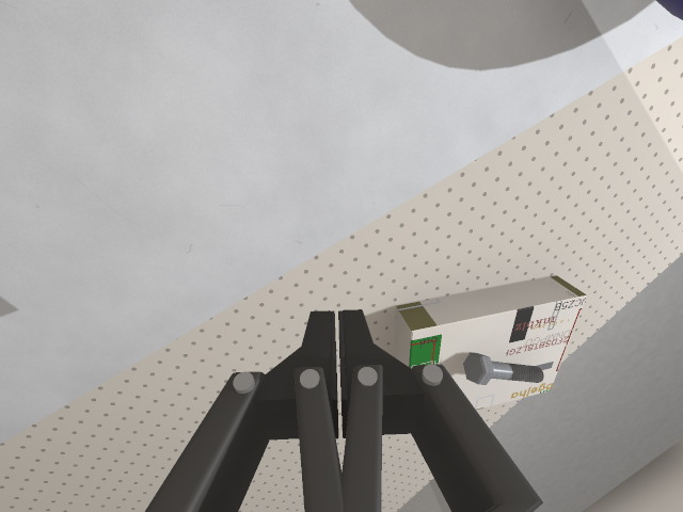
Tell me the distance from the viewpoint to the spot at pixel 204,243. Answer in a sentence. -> Relative to the camera, the spot at pixel 204,243 sits at a depth of 17.8 cm.
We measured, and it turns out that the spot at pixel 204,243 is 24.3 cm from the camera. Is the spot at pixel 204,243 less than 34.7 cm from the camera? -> Yes
